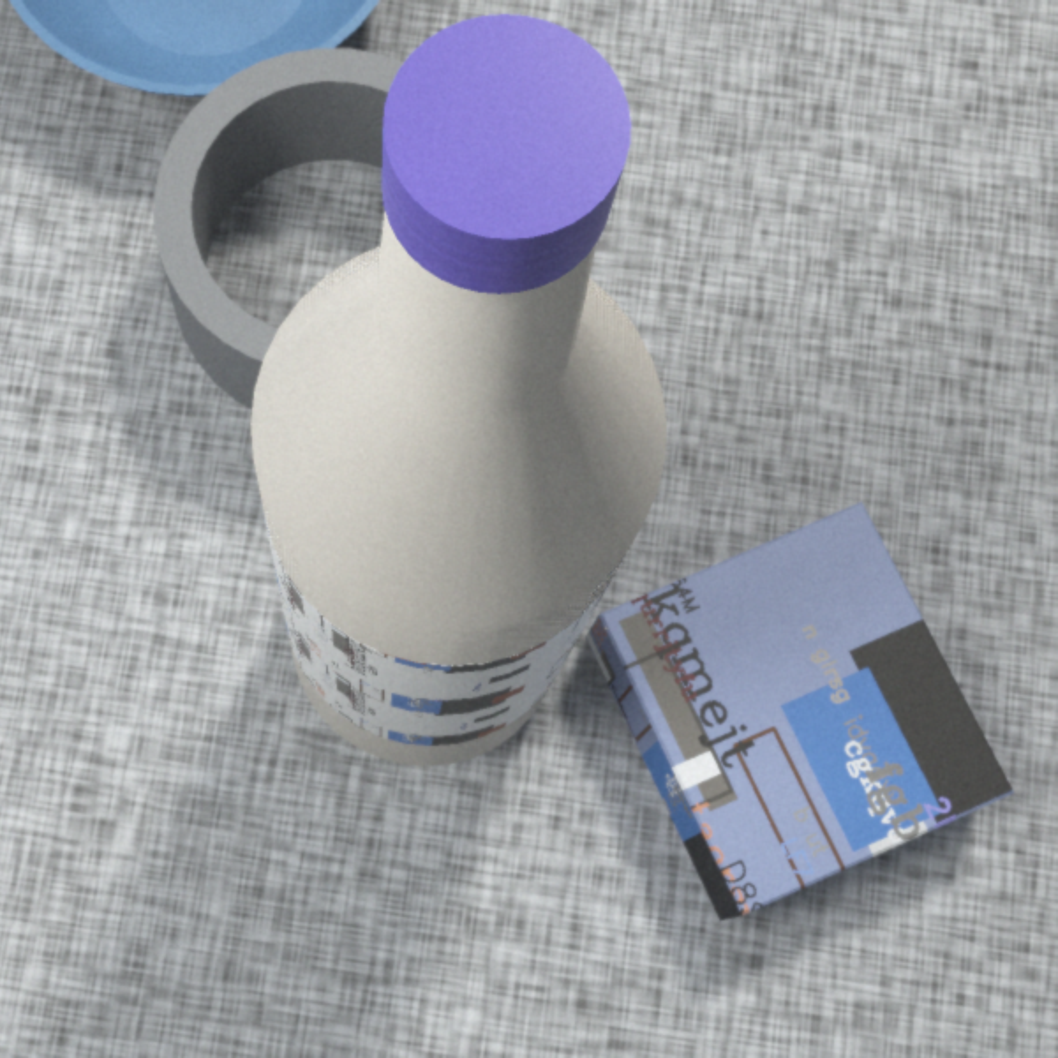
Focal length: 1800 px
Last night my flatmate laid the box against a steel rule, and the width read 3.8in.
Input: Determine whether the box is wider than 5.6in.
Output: no
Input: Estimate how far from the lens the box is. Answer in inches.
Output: That's 21.9in.
